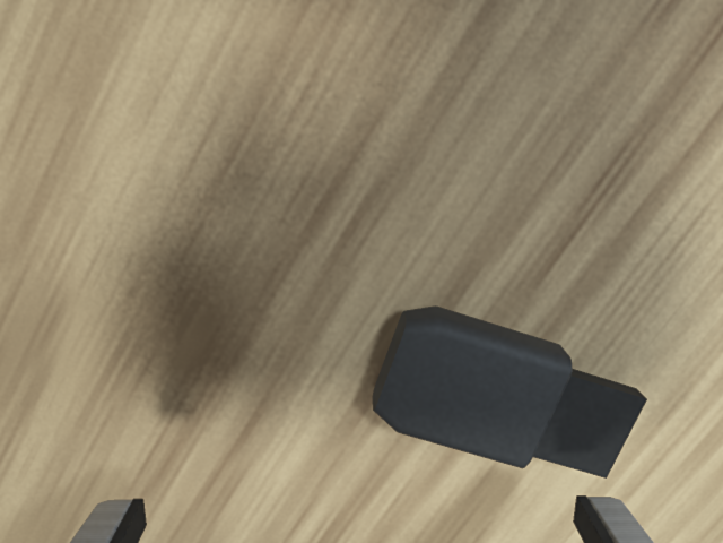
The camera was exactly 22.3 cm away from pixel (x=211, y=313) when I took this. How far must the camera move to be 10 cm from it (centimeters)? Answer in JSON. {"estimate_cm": 12.3}
